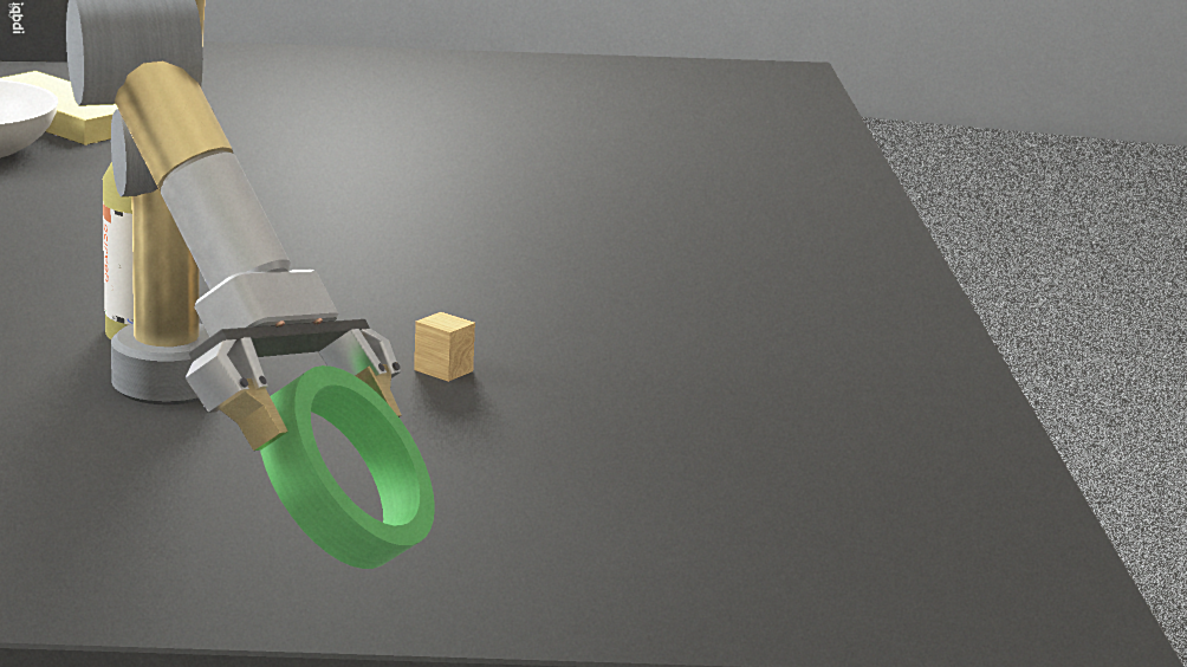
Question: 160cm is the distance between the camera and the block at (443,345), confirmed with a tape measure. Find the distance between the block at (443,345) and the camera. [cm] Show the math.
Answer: Depth ~ 160.0 cm (your figure)
No estimate is needed, so the answer is 160.0 cm.
